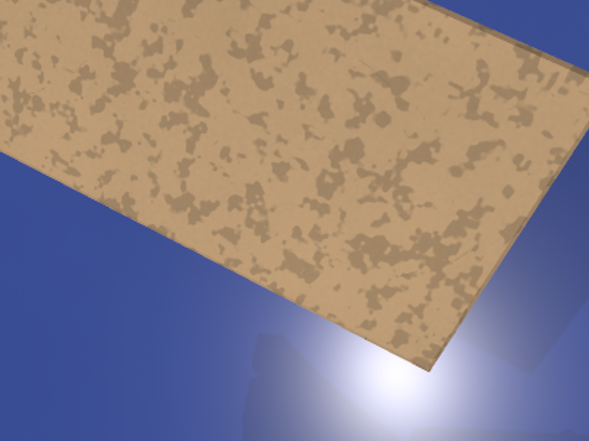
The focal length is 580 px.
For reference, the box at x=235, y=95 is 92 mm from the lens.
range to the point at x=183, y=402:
182 mm
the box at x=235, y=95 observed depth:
92 mm
